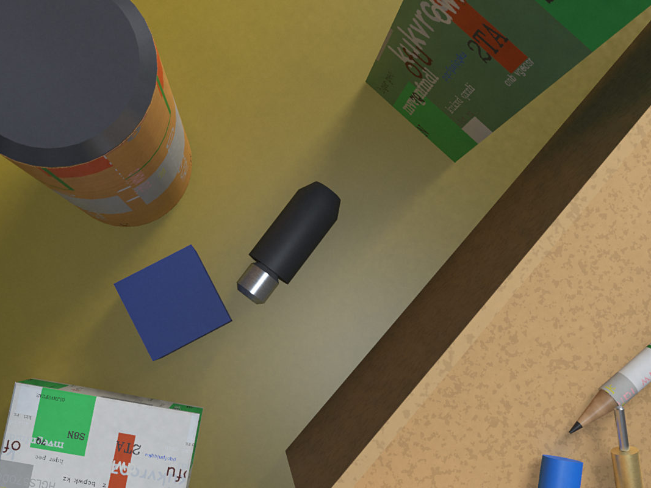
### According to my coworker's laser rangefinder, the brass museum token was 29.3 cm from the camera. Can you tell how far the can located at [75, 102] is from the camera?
20.4 cm

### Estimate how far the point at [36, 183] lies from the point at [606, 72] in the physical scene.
24.8 cm

